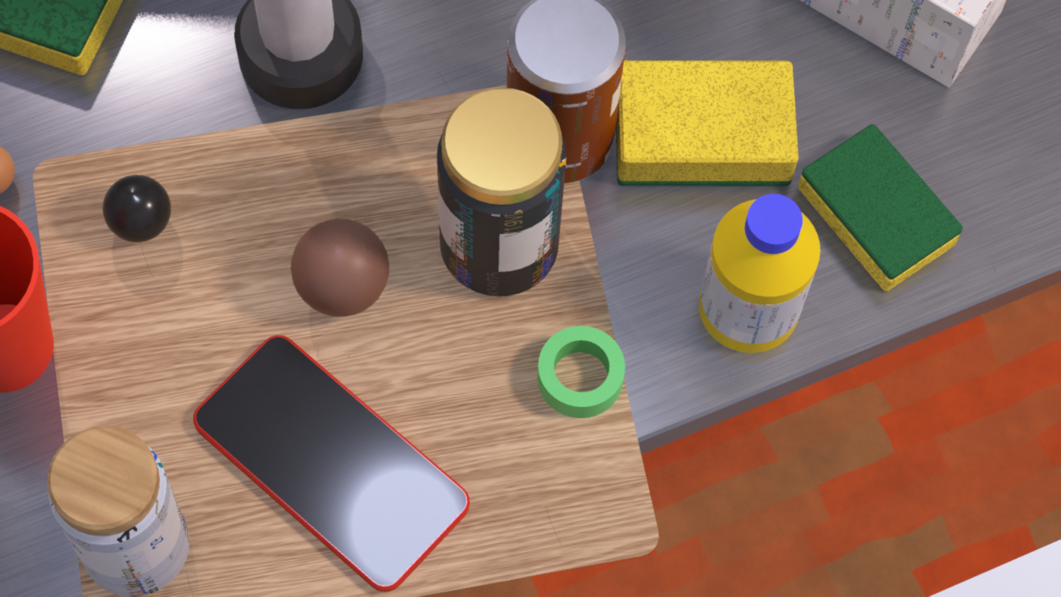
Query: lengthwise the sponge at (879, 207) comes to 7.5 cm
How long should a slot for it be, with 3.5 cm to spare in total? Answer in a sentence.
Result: That comes to 11 cm.
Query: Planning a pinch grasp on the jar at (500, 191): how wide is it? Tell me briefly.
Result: 5.7 cm wide.
